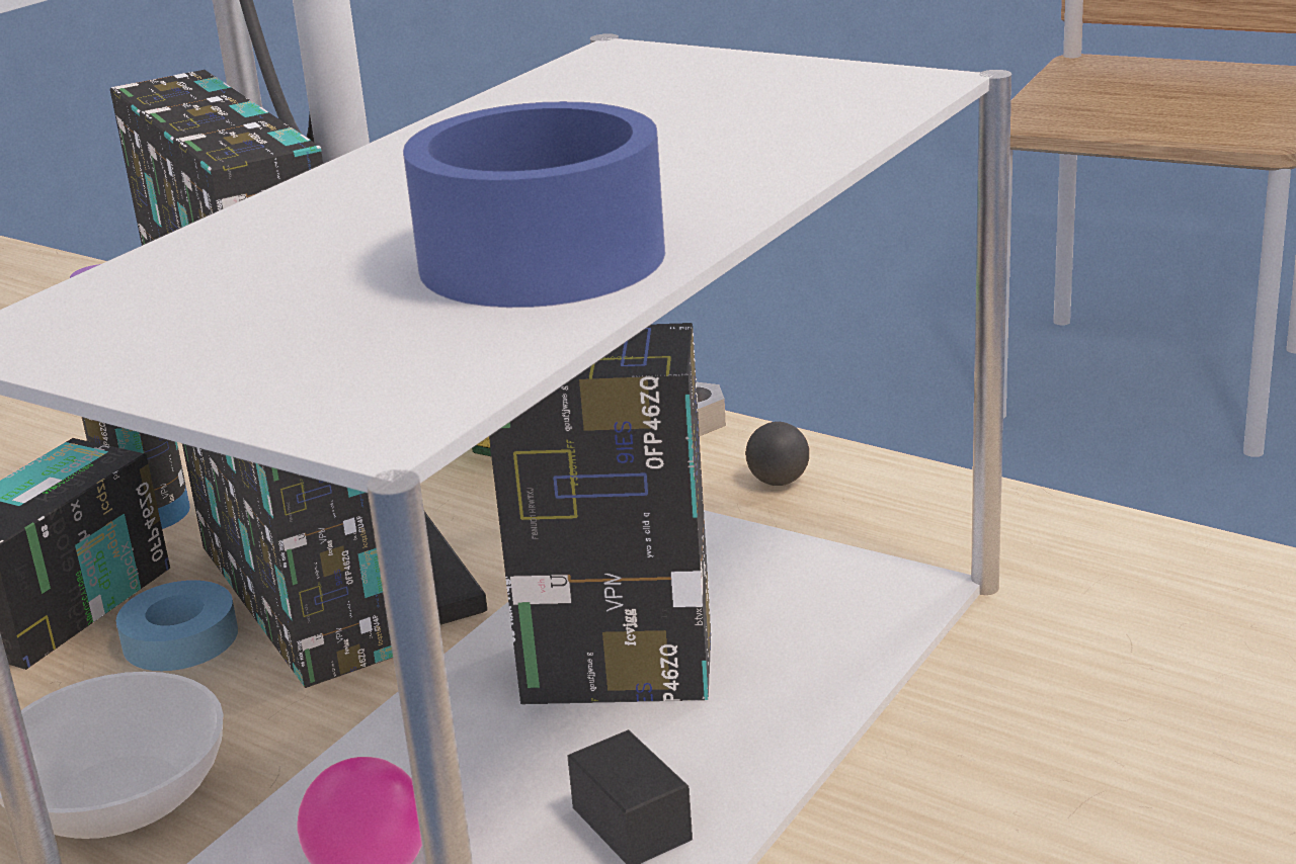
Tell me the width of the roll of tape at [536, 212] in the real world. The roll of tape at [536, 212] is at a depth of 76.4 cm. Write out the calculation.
Depth ≈ 76.4 cm (given)
Edges: (411, 214), (661, 195)
Size in the image = √((661 - 411)² + (214 - 195)²) = 251 px
Focal length ≈ 1810 px
True size = depth × size in the image / focal length = 76.4 × 251 / 1810 = 10.6 cm
